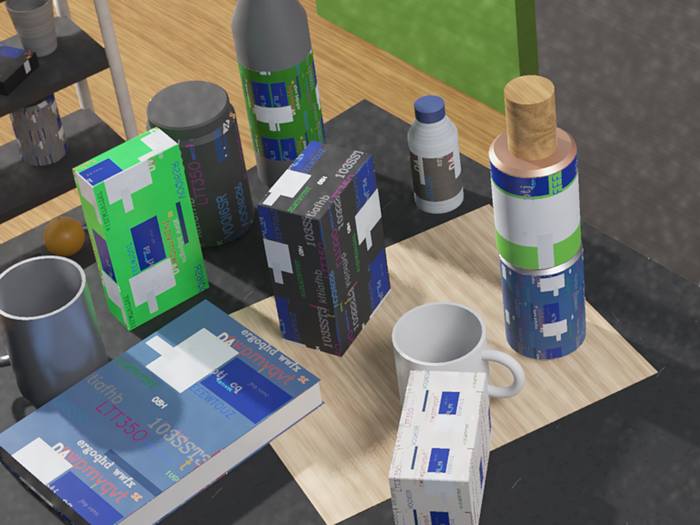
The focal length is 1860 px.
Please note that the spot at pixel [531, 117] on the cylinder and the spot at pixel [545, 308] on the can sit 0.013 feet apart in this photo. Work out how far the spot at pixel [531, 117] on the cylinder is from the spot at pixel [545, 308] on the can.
Roughly 0.7 feet. The 0.013 feet figure must have the wrong number or unit.

